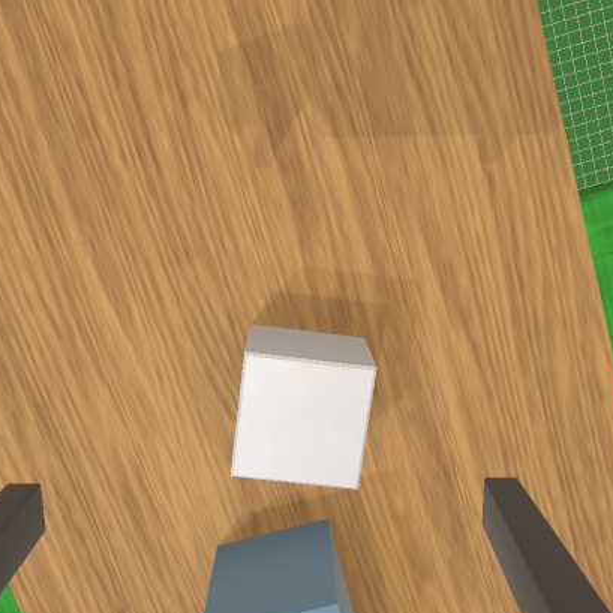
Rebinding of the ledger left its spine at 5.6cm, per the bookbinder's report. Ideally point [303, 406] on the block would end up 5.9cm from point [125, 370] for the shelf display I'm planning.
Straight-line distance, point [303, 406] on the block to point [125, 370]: 9.3cm.
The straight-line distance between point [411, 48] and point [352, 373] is 13.6cm.
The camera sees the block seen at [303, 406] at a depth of 26.6cm.
